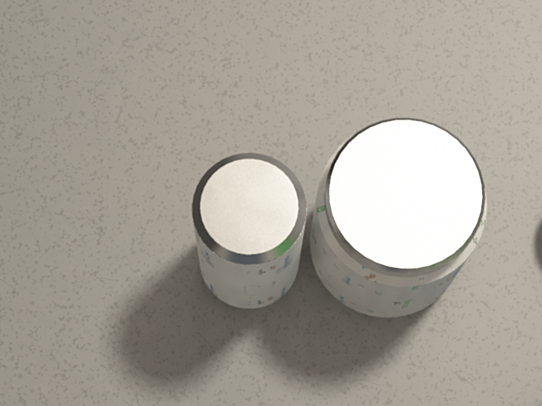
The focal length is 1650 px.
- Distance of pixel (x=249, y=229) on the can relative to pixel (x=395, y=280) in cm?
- 7.9 centimetres
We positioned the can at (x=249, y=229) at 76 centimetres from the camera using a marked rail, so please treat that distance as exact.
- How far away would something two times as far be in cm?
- 152 centimetres
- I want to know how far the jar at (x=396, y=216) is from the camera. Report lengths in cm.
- 77.7 centimetres
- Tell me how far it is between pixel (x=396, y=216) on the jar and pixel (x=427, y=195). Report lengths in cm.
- 1.8 centimetres
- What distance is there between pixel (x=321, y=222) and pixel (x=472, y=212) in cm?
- 7.3 centimetres
